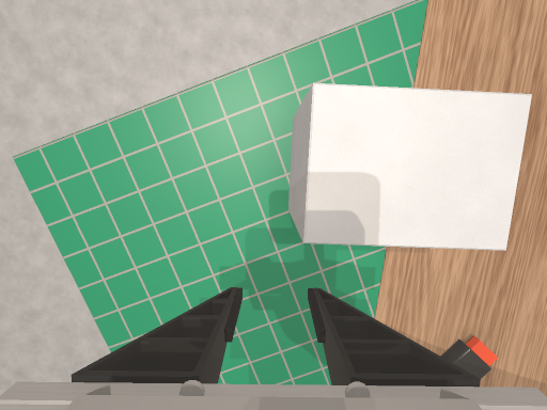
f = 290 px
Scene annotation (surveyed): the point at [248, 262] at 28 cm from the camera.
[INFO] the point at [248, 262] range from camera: 28 cm
